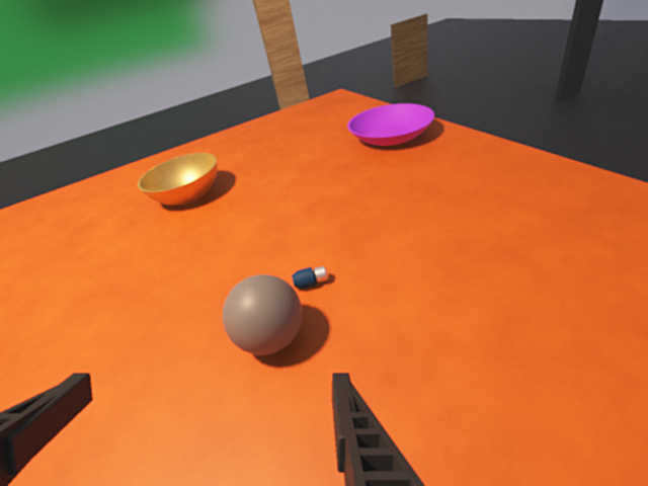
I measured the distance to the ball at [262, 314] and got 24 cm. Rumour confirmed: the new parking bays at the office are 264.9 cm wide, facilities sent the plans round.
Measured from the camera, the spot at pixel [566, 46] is 195.7 cm away.
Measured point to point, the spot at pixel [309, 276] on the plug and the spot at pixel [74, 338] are 22.8 cm apart.
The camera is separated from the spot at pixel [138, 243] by 44 cm.
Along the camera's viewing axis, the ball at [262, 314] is 24 cm out.
